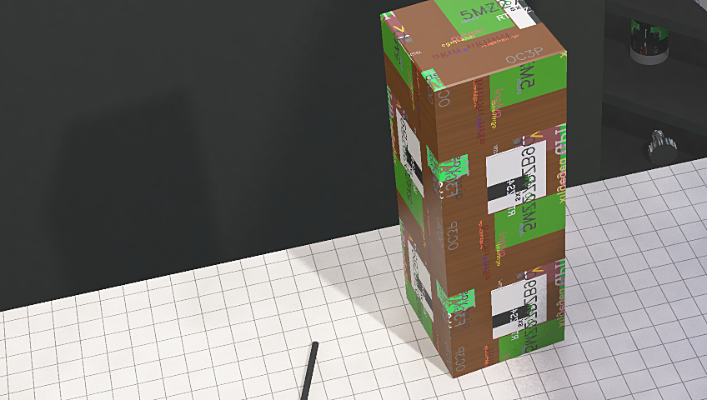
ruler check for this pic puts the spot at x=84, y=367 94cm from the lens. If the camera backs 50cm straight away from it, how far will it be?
144cm

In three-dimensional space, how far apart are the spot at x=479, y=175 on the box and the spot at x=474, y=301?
~9.5cm

